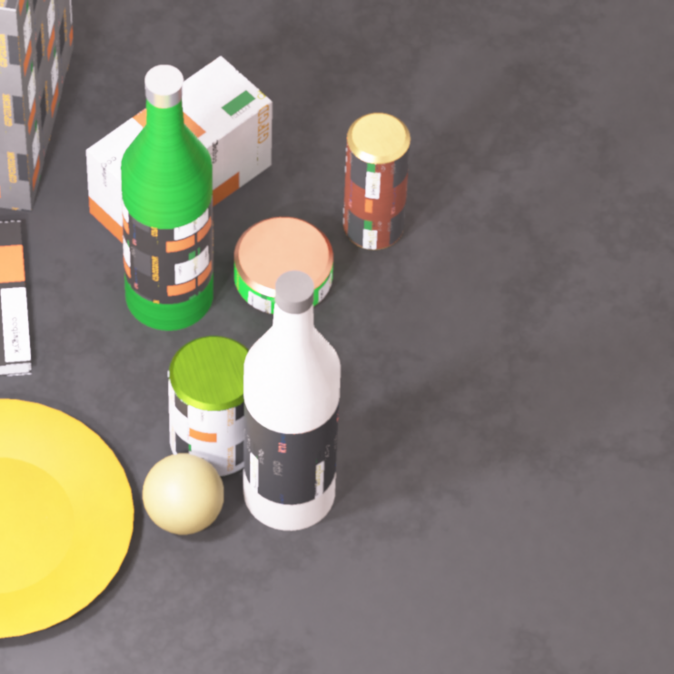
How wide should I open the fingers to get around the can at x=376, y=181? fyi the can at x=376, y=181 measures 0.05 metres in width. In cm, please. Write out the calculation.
Physical span ≈ 5.0 cm (given)
Answer: 5.0 cm
